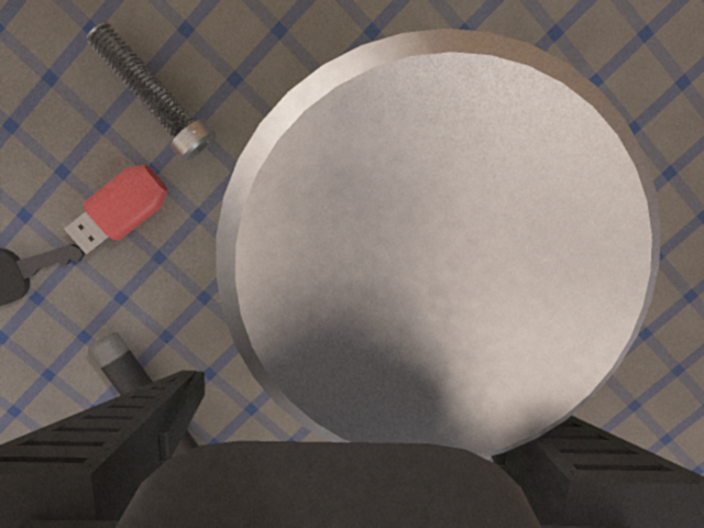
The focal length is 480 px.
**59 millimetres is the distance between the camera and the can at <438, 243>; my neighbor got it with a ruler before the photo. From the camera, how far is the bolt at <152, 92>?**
The camera is 127 millimetres from the bolt at <152, 92>.

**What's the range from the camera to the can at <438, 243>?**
Using the given value, 59 millimetres.

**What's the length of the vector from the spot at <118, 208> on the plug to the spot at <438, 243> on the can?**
It comes to 108 millimetres.

